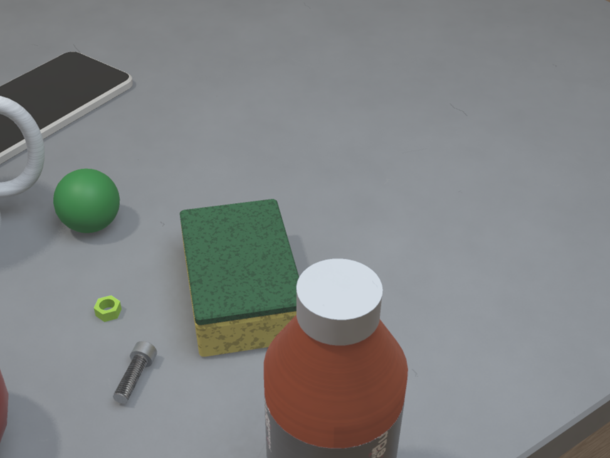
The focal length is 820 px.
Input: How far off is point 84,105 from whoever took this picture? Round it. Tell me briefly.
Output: Maybe 61 centimetres.
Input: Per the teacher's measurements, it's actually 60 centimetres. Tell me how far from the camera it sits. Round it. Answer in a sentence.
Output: No need to estimate: it's 60 centimetres.
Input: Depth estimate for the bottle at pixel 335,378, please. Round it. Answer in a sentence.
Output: It's 28 centimetres away.
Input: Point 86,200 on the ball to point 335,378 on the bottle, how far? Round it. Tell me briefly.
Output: 25 centimetres
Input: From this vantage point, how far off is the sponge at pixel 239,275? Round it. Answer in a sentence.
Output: That's 43 centimetres.
